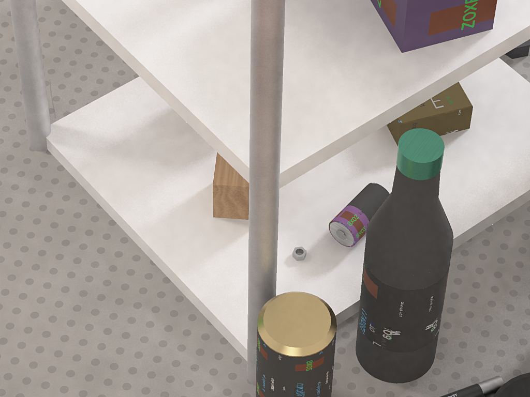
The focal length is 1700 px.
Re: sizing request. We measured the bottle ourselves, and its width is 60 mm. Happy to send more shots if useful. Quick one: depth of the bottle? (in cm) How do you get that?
Actual size = 6.0 cm (your figure)
Edge pixels: (364, 251), (450, 260)
Apparent size = √((450 - 364)² + (260 - 251)²) = 86 px
Depth = focal length × actual size / apparent size = 1700 × 6.0 / 86 = 118.6 cm
